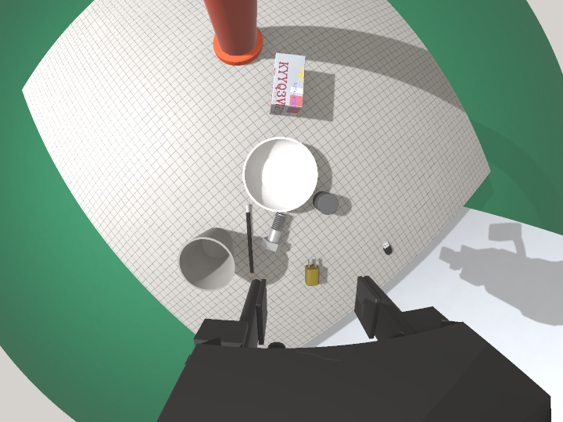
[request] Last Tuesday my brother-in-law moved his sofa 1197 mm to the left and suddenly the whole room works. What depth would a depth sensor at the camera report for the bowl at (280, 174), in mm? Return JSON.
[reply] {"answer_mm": 410}
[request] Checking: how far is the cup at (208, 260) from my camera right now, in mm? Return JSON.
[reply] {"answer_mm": 409}
